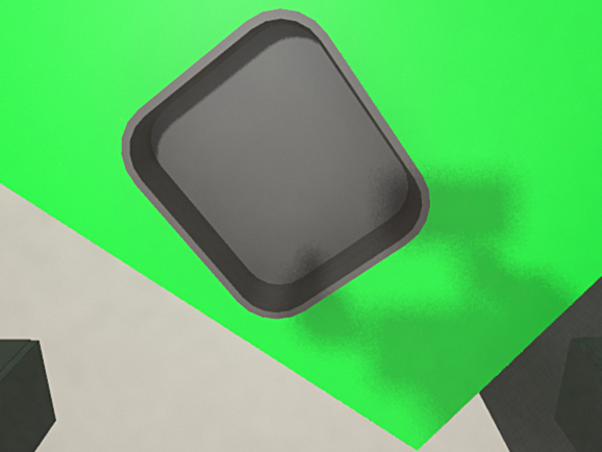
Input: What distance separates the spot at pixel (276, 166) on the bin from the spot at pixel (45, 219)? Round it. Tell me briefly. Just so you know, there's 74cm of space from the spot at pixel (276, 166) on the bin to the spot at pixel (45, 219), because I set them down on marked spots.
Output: Straight line: 74cm.
